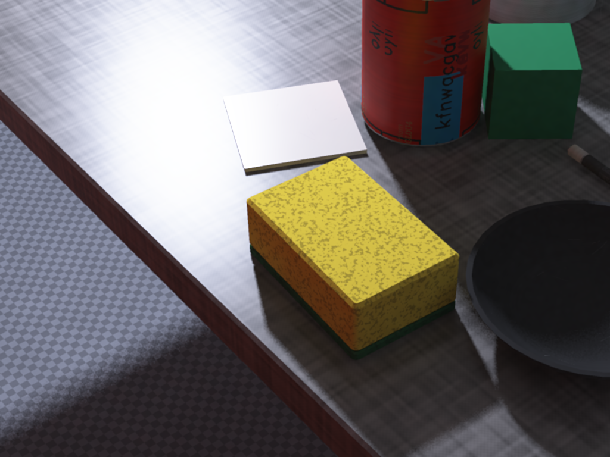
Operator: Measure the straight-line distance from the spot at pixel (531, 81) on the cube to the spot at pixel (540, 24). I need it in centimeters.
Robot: As the crow flies, the spot at pixel (531, 81) on the cube to the spot at pixel (540, 24) is 5.1 cm.
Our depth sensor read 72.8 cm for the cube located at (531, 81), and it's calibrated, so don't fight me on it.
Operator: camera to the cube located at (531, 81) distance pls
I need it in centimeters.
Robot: The distance between the lens and the cube located at (531, 81) is 72.8 cm.
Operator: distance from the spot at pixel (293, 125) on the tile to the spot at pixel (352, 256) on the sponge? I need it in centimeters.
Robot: The spot at pixel (293, 125) on the tile and the spot at pixel (352, 256) on the sponge are 16.6 cm apart.
